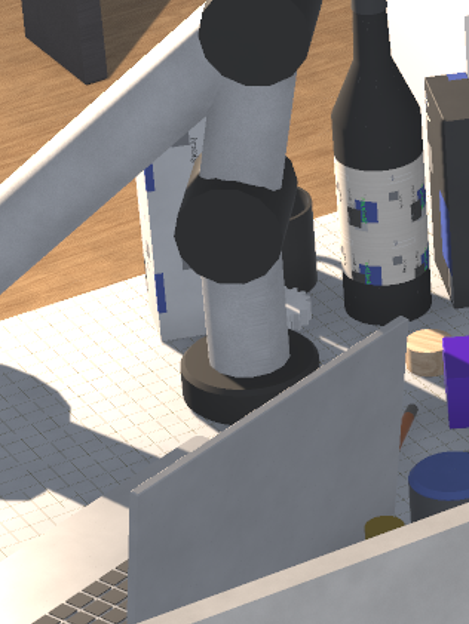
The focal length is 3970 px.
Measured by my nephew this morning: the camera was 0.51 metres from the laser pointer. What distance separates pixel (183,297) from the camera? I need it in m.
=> 3.4
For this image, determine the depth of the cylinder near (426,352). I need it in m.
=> 3.32
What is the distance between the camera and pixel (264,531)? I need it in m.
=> 2.99
